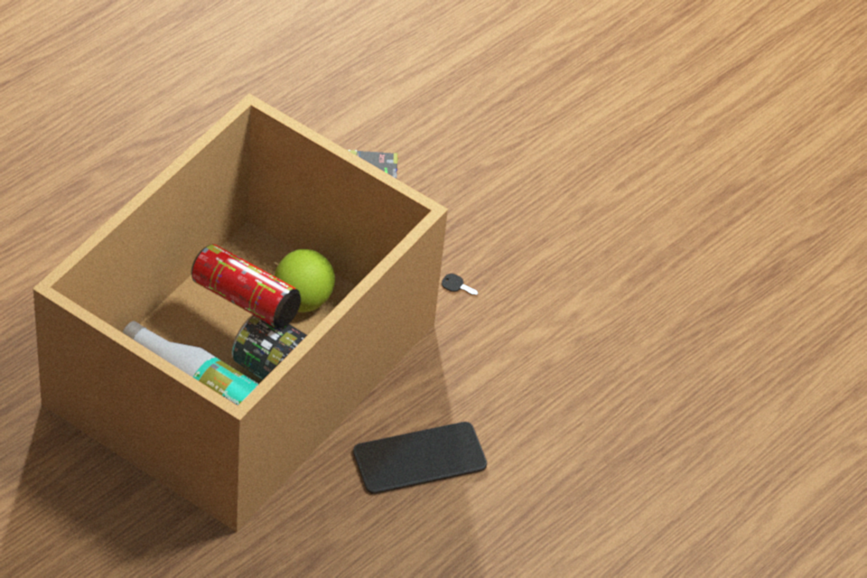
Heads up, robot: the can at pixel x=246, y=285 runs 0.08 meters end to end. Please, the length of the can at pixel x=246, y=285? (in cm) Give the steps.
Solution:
Real span = 8.0 cm (as stated)
There's nothing to calculate: the length is 8.0 cm.
